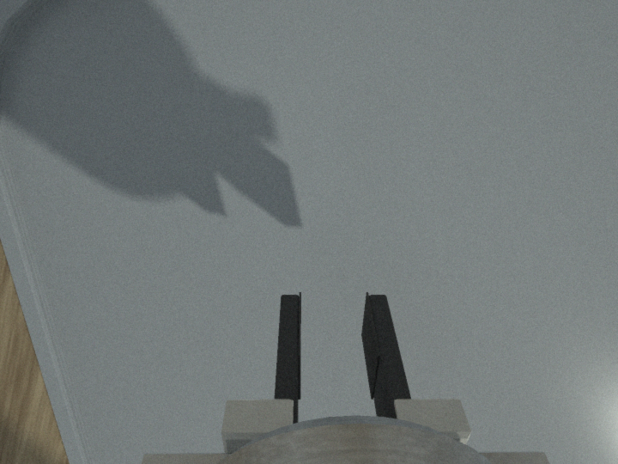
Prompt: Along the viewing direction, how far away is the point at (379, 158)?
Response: ~156 millimetres.

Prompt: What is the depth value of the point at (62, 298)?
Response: ~192 millimetres.

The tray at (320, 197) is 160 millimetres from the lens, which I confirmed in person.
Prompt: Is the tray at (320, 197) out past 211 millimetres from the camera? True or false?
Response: False.

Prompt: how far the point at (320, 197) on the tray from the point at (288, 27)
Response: ~60 millimetres.

